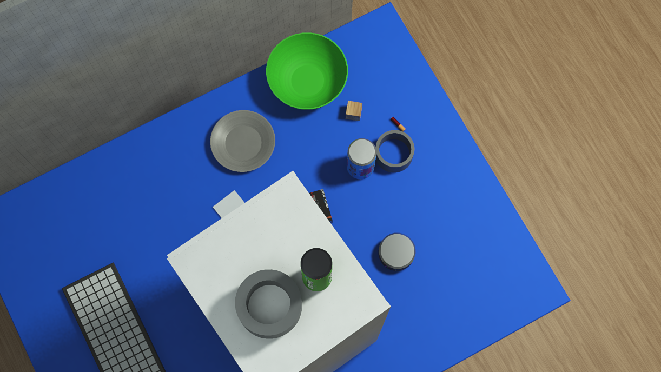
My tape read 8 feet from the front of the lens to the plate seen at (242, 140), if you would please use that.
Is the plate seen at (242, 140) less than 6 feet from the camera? Nope
